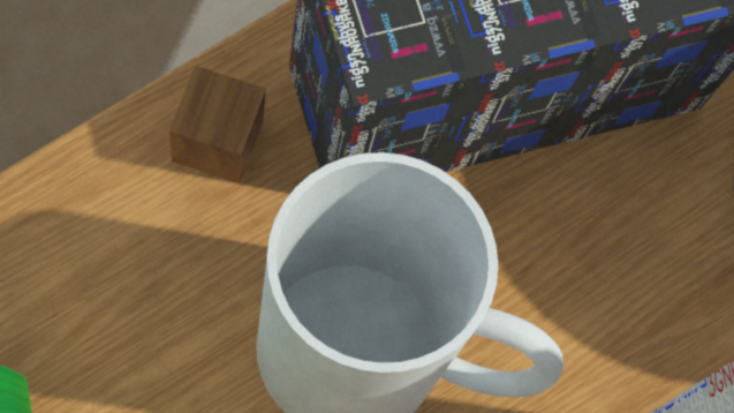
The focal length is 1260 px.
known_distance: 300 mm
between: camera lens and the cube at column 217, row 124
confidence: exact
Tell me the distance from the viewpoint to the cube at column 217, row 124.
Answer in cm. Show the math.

Distance from the camera = 30.0 cm (your figure)
No estimate is needed, so the answer is 30.0 cm.
